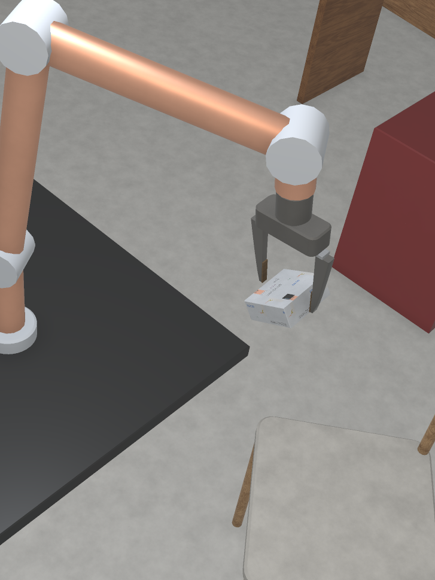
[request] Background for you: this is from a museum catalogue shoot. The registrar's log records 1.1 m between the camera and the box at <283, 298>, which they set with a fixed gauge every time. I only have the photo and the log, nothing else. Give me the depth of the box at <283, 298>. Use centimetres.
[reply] 110 centimetres
